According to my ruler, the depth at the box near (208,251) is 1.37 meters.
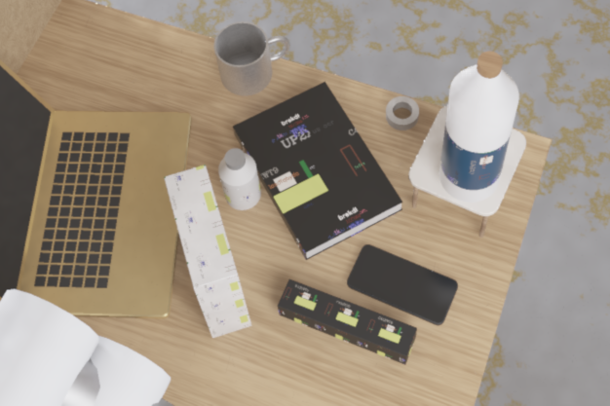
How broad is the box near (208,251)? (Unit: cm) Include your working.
Distance from the camera ≈ 137.0 cm (as stated)
Edges: (186, 257), (228, 245)
Apparent span = √((228 - 186)² + (257 - 245)²) = 44 px
Focal length ≈ 1070 px
Physical span = distance from the camera · apparent span / focal length = 137.0 · 44 / 1070 = 5.6 cm
